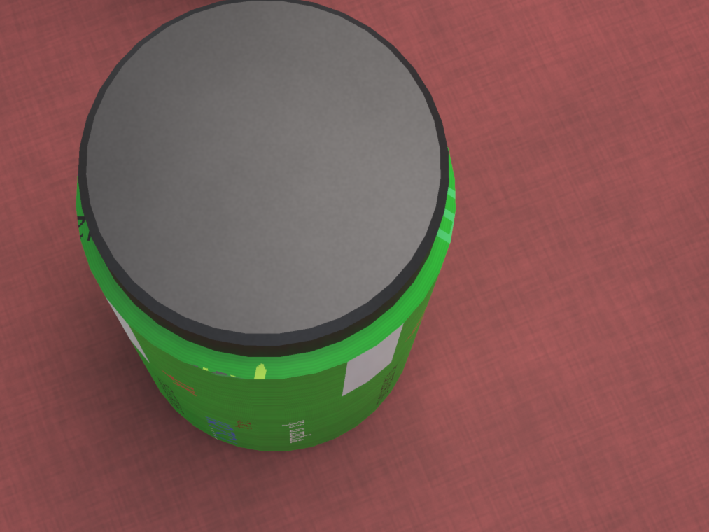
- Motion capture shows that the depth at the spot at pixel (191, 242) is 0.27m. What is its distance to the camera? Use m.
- 0.27m
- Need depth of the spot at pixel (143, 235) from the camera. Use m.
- approx. 0.27m
